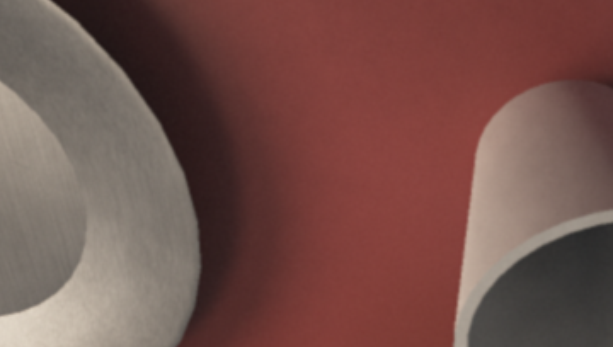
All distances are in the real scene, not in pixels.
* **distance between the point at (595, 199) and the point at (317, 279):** 13.7 centimetres
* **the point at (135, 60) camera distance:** 24.4 centimetres
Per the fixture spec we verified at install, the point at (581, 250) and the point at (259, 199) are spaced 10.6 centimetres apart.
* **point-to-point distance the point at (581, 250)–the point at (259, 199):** 10.6 centimetres
